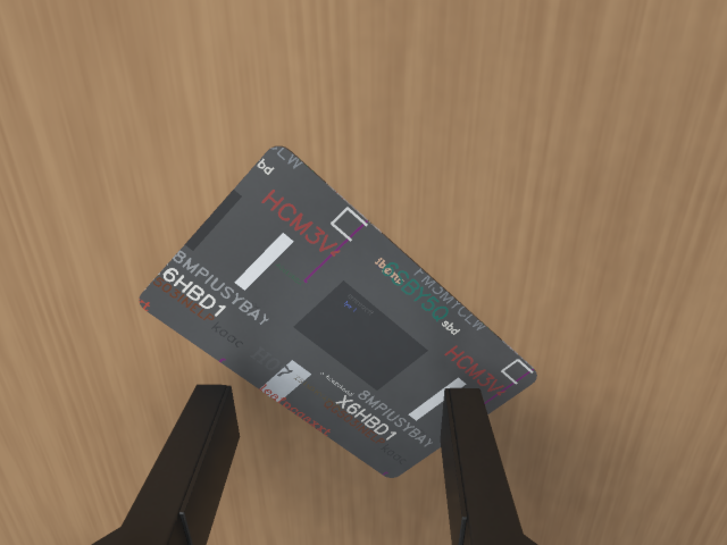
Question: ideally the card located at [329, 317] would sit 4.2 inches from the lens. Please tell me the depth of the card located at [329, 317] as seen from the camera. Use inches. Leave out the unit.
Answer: 5.1

